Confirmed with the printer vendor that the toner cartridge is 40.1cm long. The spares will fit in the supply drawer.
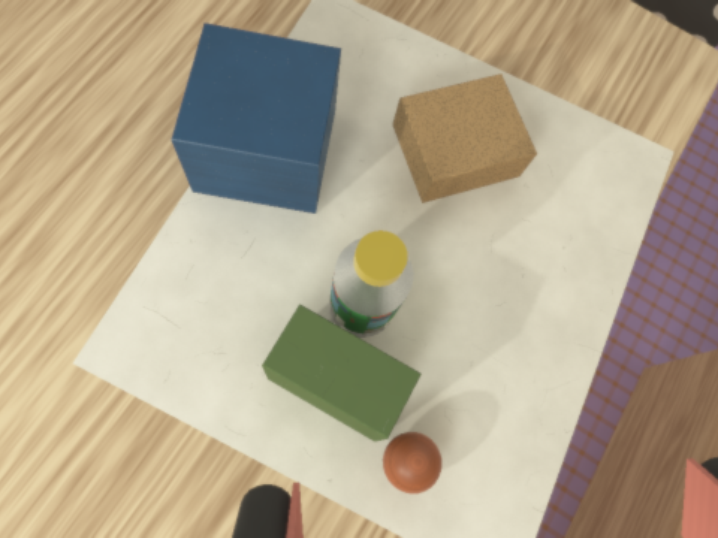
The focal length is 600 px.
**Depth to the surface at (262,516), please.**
I'd estimate 9.1cm.

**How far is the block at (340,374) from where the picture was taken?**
Around 36.6cm.

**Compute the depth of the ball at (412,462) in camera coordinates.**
Roughly 38.4cm from the viewpoint.

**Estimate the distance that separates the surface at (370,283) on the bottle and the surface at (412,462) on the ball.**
I'd say 12.5cm.

